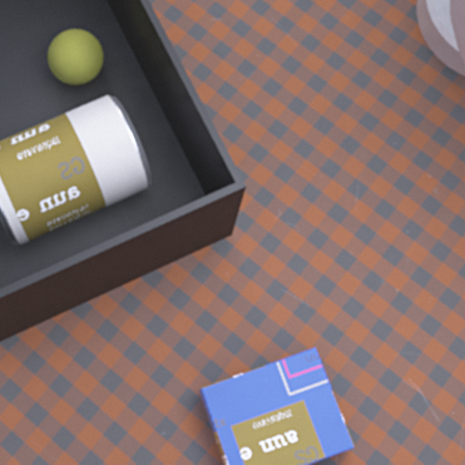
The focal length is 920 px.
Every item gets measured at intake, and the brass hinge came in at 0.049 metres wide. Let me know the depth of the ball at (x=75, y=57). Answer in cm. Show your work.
Actual size ~ 4.2 cm
Endpoints: (56, 37), (95, 76)
Size in the image = sqrt((95 - 56)**2 + (76 - 37)**2) = 55 px
Depth = focal length * actual size / size in the image = 920 * 4.2 / 55 = 70.3 cm
